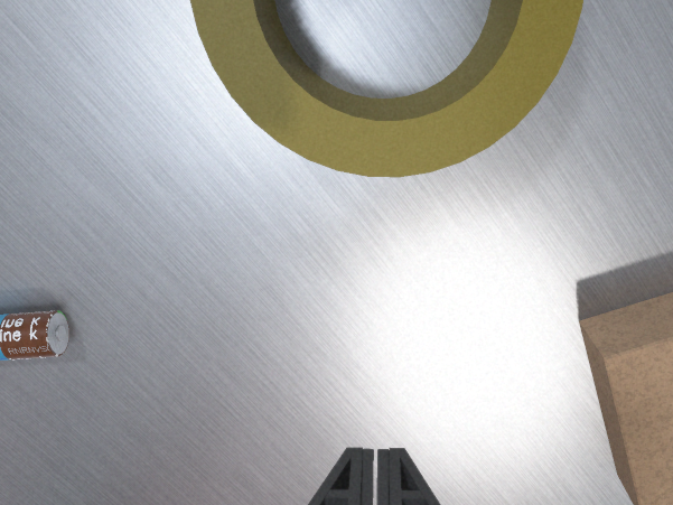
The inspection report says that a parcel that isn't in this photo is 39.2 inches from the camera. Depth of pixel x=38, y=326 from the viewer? Approximately 10.2 inches
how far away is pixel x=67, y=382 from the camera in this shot Approximately 11.2 inches
